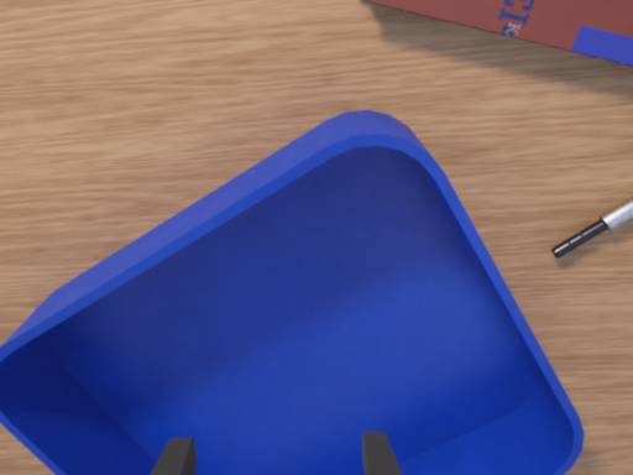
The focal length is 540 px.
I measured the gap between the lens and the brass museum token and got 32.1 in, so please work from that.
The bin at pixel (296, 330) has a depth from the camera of 12.4 in.
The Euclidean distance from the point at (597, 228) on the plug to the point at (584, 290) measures 1.7 in.
